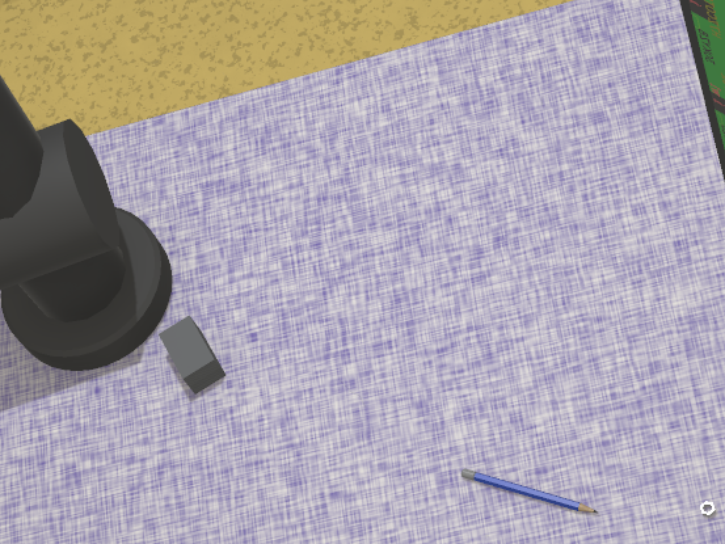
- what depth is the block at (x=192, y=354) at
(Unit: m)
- approximately 1.7 m
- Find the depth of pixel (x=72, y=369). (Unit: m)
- approximately 1.75 m
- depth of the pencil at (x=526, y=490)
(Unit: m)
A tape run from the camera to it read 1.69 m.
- 1.69 m
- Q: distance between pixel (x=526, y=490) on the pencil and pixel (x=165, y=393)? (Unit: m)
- approximately 0.34 m
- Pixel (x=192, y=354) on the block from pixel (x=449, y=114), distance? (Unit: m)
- approximately 0.32 m
